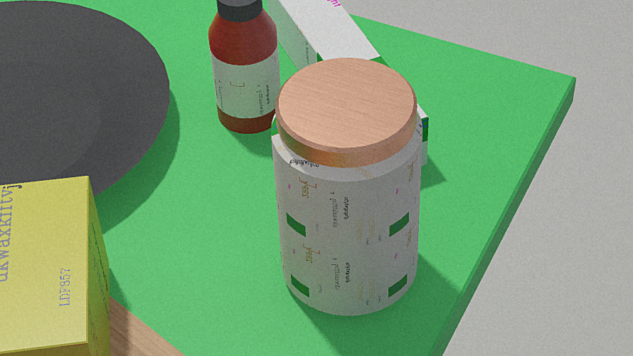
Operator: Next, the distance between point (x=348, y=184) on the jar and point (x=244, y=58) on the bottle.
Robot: The distance is about 18.8 cm.
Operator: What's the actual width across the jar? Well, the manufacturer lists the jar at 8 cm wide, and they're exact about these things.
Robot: 8 cm
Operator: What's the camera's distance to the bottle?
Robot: That's 79.7 cm.
